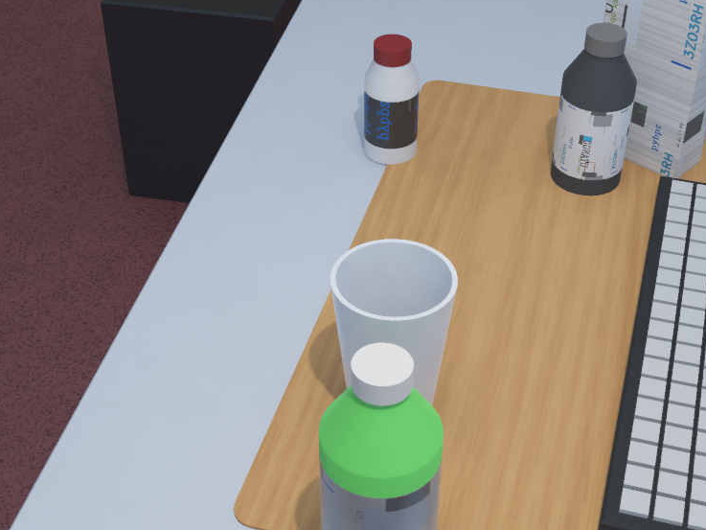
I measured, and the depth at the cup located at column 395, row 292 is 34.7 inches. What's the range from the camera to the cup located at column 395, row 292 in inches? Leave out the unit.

34.7

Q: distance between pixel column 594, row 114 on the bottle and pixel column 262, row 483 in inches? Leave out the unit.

18.4

